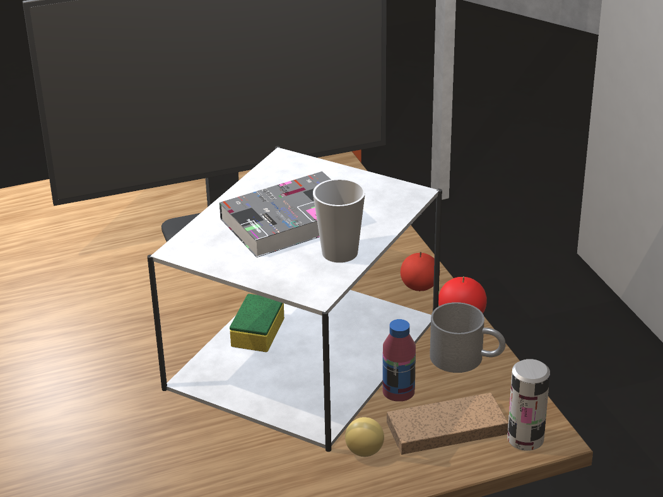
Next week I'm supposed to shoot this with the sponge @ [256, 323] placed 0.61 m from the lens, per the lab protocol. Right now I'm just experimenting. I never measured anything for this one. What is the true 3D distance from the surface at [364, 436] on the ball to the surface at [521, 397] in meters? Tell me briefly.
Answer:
Around 0.23 m, point to point.
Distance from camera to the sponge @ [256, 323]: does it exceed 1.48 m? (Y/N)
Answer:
Y
